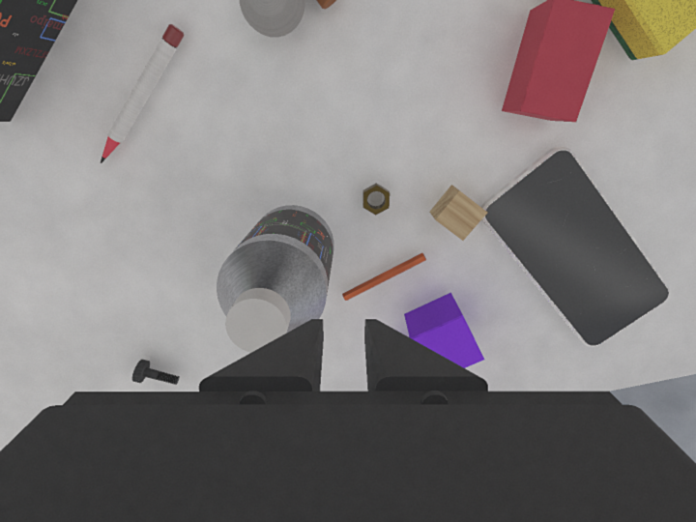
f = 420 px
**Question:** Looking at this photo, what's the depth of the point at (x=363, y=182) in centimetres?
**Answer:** approximately 31.4 centimeters

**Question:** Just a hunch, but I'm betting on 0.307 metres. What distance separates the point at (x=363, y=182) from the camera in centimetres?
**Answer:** approximately 31.4 centimeters

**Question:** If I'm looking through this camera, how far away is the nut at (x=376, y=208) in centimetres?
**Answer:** approximately 31.3 centimeters

